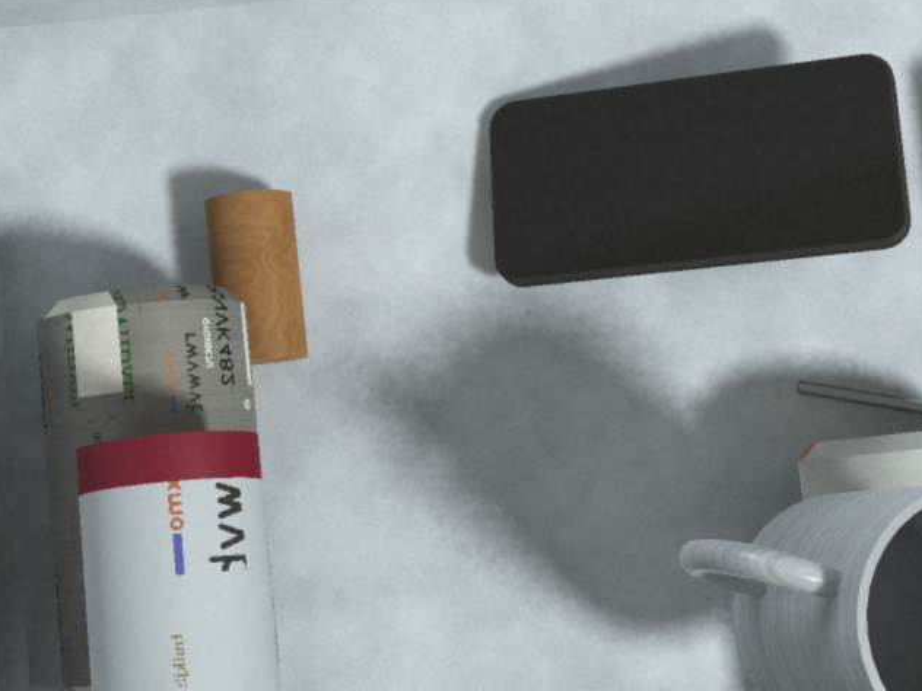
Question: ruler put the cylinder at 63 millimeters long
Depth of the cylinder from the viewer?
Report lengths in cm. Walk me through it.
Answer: Physical span = 6.3 cm (from the question)
Edge pixels: (247, 191), (264, 363)
Apparent span = √((264 - 247)² + (363 - 191)²) = 173 px
Focal length ≈ 2060 px
Depth = focal length · physical span / apparent span = 2060 · 6.3 / 173 = 75.0 cm
